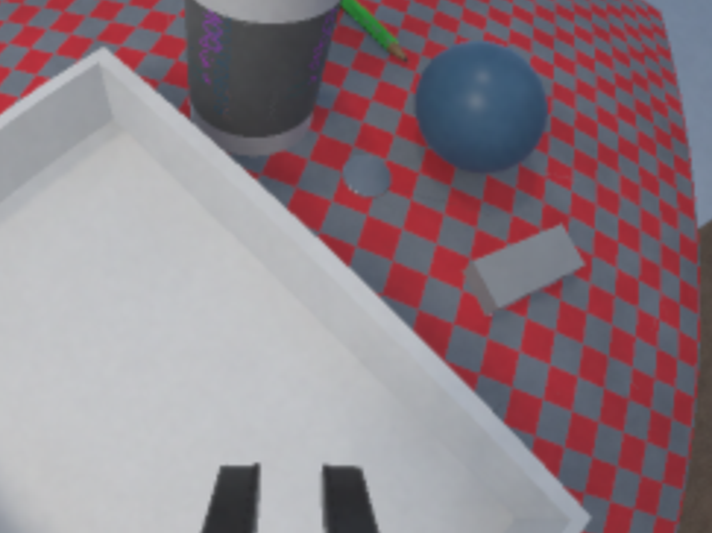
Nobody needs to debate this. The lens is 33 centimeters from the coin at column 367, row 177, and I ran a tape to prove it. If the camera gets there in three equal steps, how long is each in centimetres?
11
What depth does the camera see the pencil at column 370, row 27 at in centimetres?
38.2
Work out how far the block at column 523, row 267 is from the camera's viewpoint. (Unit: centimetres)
31.5
